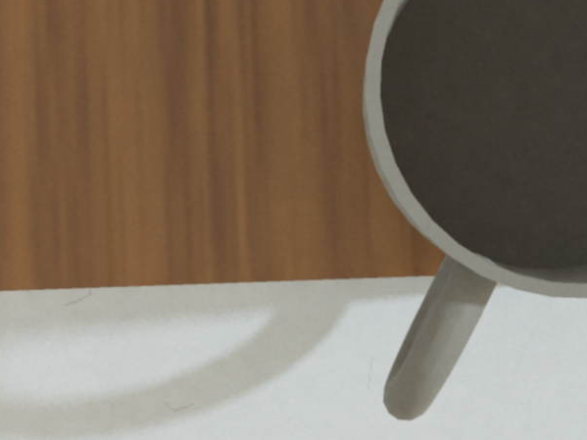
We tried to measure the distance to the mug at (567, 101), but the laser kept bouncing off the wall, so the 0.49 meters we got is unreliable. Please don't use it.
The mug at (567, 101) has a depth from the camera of 0.675 meters.
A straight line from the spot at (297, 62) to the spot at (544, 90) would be 0.059 meters long.
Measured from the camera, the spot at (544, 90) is 0.675 meters away.
